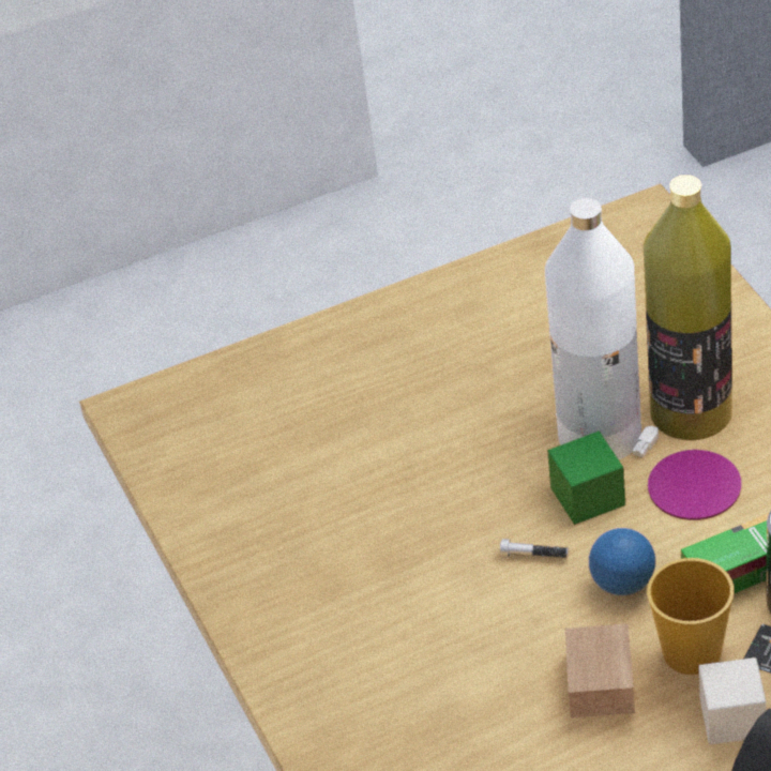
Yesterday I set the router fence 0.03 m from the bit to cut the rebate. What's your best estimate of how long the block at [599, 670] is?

0.09 m

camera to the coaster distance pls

2.5 m

